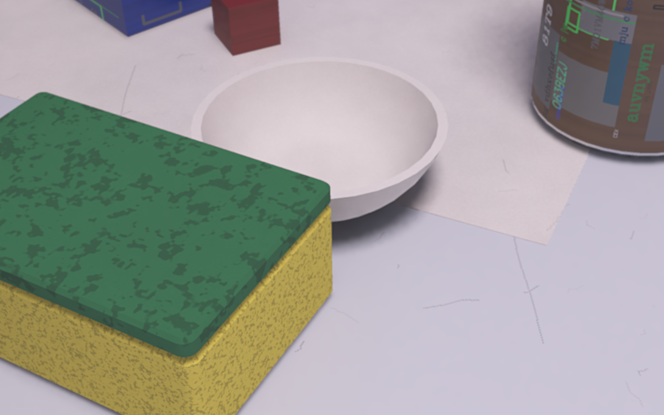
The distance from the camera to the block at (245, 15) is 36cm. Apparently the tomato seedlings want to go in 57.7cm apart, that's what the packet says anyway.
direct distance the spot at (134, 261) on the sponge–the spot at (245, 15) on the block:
16.6cm
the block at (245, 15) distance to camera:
36cm
